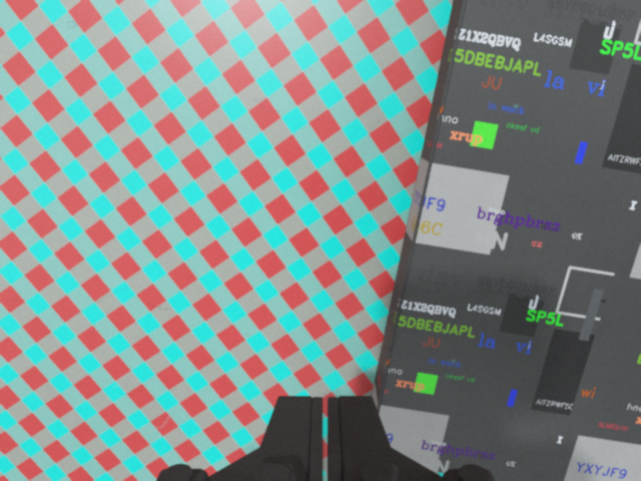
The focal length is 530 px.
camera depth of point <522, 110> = 175 millimeters
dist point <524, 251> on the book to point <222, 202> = 111 millimeters
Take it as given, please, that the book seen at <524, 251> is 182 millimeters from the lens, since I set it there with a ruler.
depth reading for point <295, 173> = 194 millimeters
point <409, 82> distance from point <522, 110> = 39 millimeters
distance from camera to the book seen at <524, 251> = 182 millimeters
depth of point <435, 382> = 195 millimeters
